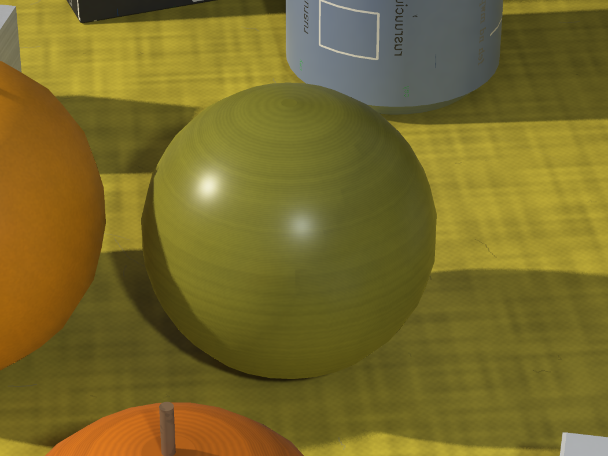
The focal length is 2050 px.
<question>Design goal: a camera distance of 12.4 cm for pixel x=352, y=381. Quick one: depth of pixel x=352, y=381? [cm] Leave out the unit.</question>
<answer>47.3</answer>
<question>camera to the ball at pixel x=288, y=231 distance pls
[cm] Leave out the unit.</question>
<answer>43.1</answer>
